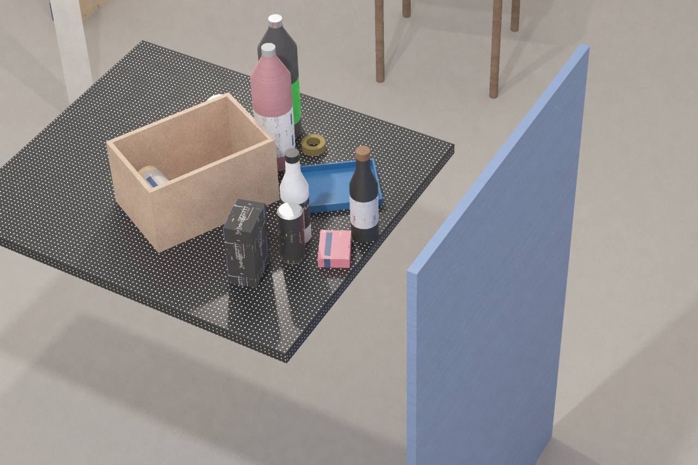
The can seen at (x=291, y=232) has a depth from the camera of 321 cm.
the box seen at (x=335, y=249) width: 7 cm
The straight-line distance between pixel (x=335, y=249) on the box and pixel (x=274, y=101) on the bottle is 37 cm.
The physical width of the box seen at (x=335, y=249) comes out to 7 cm.
